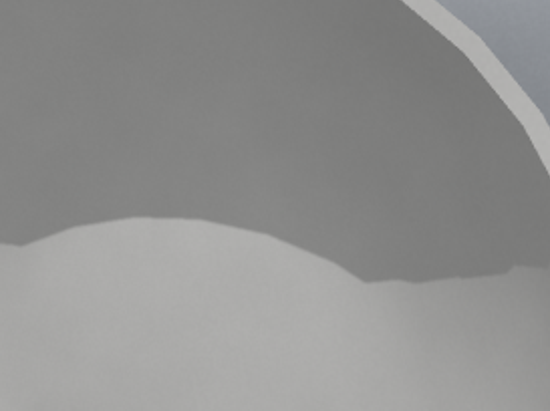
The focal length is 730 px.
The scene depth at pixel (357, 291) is 5.8 inches.
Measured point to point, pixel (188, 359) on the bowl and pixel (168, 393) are 0.4 inches apart.
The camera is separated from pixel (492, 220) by 4.9 inches.
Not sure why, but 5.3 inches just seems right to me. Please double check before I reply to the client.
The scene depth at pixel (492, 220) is 4.9 inches.
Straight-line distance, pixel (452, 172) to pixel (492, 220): 0.4 inches.
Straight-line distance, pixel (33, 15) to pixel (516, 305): 4.1 inches.
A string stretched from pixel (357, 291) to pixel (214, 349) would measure 1.3 inches.
